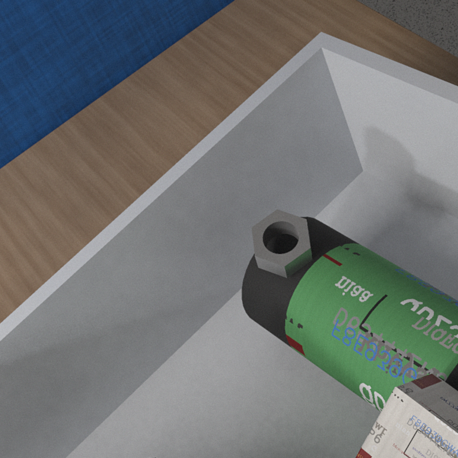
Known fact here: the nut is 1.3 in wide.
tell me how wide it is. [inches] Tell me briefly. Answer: It's 1.3 in.
